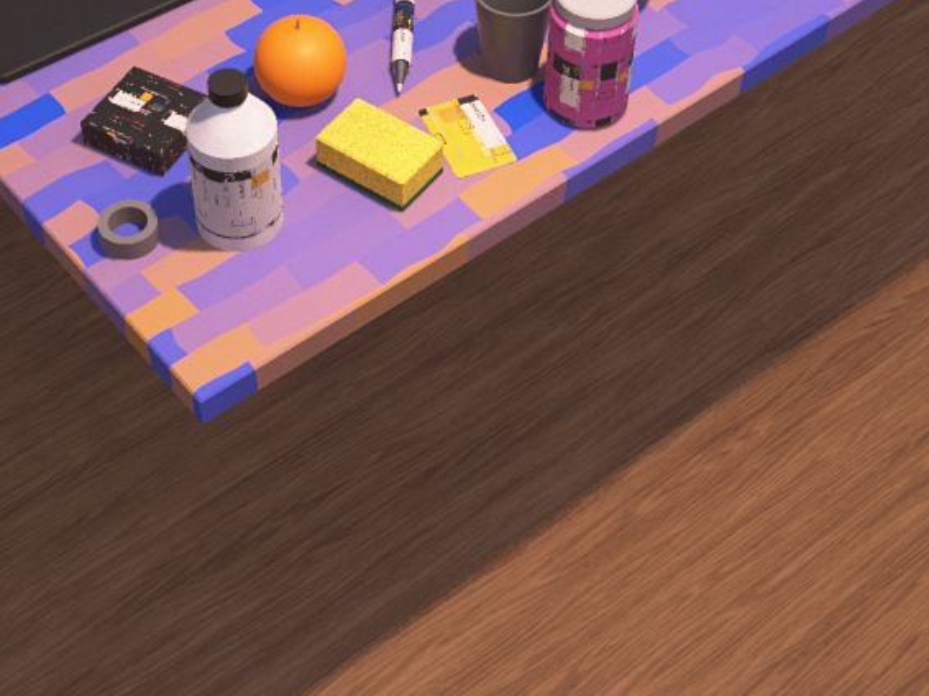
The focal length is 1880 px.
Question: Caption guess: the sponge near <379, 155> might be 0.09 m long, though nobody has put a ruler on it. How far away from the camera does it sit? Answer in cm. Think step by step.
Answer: True span ≈ 9.7 cm
Edges: (327, 125), (431, 182)
Span in pixels = √((431 − 327)² + (182 − 125)²) = 119 px
Distance = focal length × true span ÷ span in pixels = 1880 × 9.7 ÷ 119 = 153.2 cm
